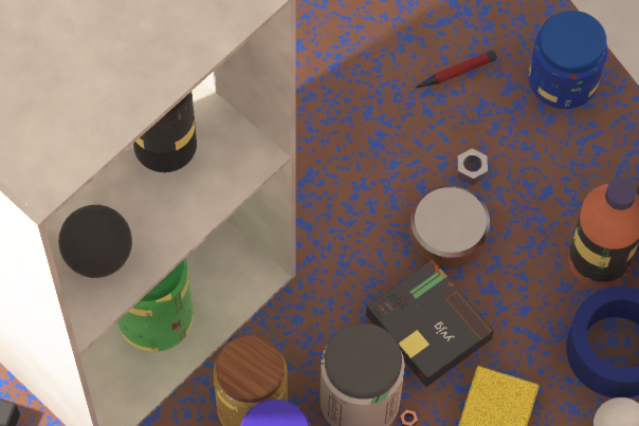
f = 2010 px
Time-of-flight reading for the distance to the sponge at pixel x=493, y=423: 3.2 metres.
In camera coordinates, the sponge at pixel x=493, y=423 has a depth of 3.2 metres.
